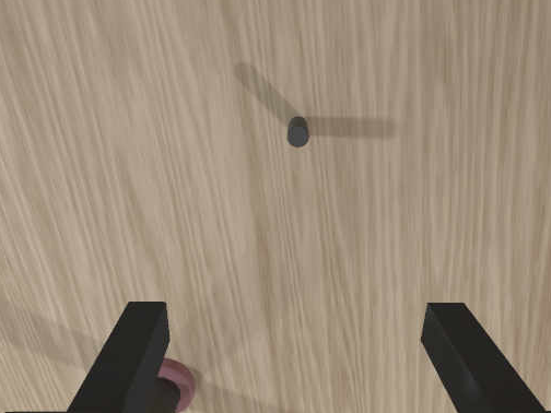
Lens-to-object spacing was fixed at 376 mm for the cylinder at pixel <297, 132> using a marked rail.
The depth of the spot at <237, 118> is 450 mm.
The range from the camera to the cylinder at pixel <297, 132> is 376 mm.
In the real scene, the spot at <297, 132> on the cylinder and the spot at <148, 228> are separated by 244 mm, point to point.
